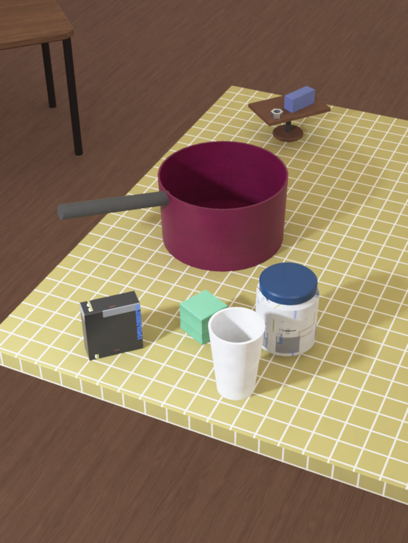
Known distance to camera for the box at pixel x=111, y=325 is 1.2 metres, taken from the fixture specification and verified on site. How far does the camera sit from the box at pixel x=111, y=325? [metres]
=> 1.2 m.
